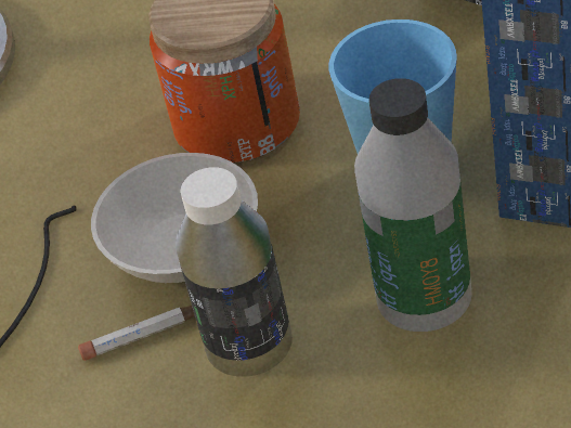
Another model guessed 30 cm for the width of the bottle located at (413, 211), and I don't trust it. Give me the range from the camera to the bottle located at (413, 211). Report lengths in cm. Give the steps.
Actual size: about 5.6 cm
Opposite edges: (361, 210), (462, 199)
Size in the image = sqrt((462 - 361)^2 + (210 - 199)^2) = 102 px
Focal length: about 1680 px
Distance from the camera = focal length * actual size / size in the image = 1680 * 5.6 / 102 = 92.2 cm
